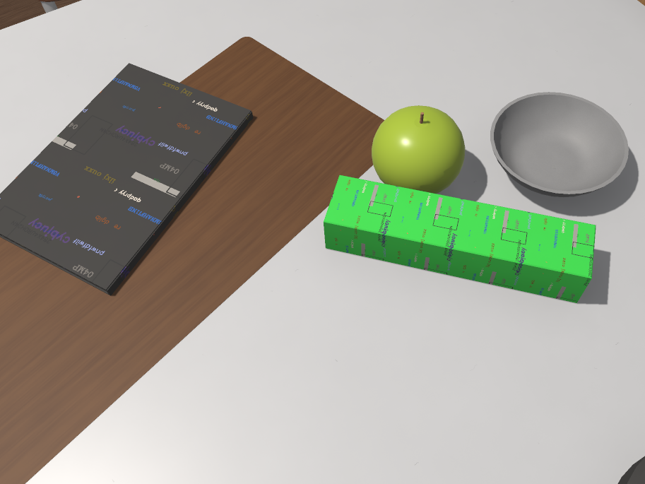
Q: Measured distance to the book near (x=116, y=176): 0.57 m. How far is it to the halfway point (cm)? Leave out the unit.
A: 28.5
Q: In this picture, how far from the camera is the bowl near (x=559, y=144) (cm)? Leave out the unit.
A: 57.3
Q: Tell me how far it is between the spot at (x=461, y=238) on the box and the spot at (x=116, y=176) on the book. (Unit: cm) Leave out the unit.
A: 30.1
